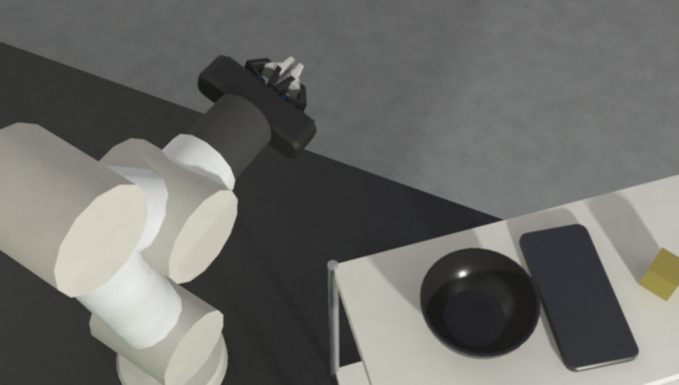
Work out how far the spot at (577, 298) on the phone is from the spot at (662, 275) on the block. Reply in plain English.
In the real scene, the spot at (577, 298) on the phone and the spot at (662, 275) on the block are separated by 80mm, point to point.
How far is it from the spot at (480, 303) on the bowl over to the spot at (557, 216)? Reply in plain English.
The direct distance between the spot at (480, 303) on the bowl and the spot at (557, 216) works out to 133mm.
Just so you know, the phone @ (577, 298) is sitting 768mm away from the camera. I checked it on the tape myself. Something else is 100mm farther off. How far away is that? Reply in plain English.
That comes to 868mm.
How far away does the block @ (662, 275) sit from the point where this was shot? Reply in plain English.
Along the camera's viewing axis, the block @ (662, 275) is 757mm out.
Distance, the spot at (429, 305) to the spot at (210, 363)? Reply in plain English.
Between the spot at (429, 305) and the spot at (210, 363), the distance is 370mm.
